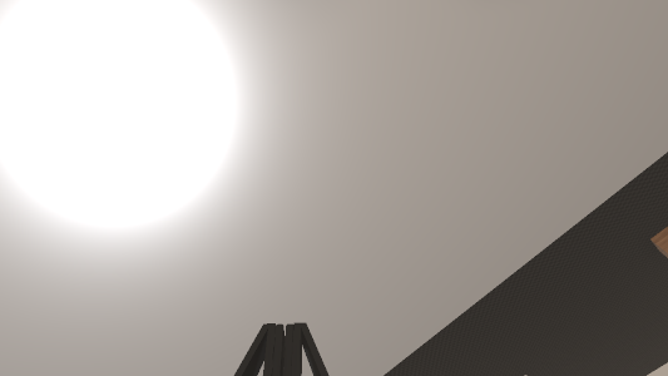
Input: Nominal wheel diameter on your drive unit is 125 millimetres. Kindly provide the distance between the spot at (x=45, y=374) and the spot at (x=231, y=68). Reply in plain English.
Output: The straight-line distance between the spot at (x=45, y=374) and the spot at (x=231, y=68) is 360 millimetres.
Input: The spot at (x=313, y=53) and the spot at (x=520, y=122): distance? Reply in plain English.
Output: A straight line from the spot at (x=313, y=53) to the spot at (x=520, y=122) would be 203 millimetres long.
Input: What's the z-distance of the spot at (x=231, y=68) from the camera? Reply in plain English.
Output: The spot at (x=231, y=68) has a depth from the camera of 288 millimetres.
